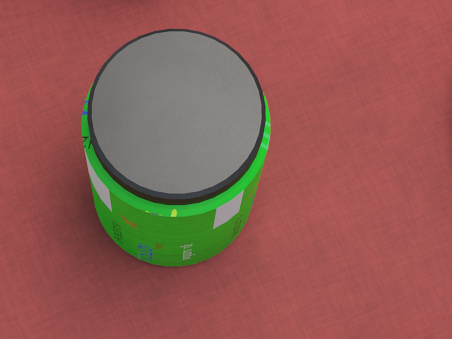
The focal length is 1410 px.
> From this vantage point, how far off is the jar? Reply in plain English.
The camera is 59.8 centimeters from the jar.
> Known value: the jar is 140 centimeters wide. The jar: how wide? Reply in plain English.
It looks closer to 8.2 centimeters, so I'd double-check that 140 centimeters.
